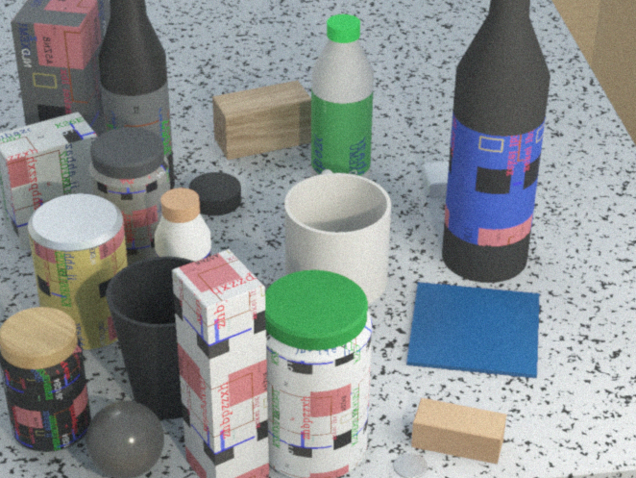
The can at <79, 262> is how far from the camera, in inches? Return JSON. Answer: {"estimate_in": 42}
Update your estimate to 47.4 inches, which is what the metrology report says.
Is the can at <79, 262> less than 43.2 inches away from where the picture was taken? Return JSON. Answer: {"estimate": false}
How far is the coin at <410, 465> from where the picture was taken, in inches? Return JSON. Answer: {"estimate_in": 45.4}
